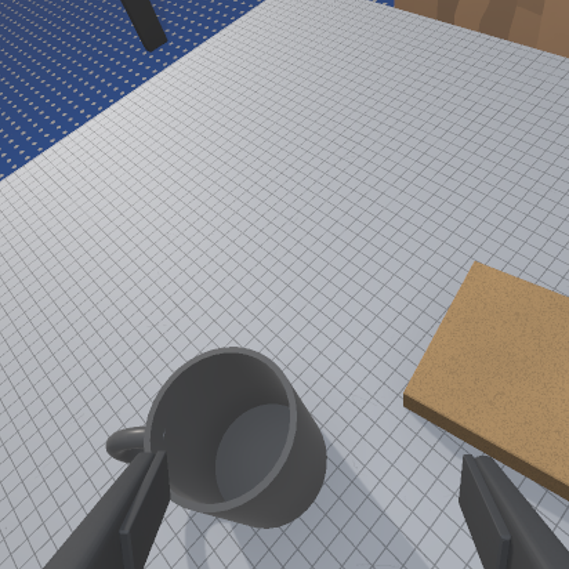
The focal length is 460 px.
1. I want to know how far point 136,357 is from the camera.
34.1 cm
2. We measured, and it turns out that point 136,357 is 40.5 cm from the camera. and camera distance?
40.5 cm
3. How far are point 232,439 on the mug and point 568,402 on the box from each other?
22.5 cm
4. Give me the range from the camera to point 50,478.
36.8 cm
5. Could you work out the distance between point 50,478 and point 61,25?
301.6 cm
